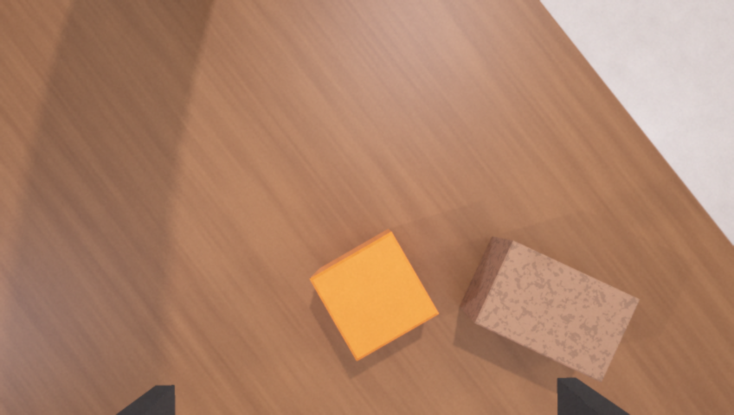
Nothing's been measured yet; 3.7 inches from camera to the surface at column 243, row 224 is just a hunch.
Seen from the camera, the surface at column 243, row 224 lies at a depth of 11.7 inches.
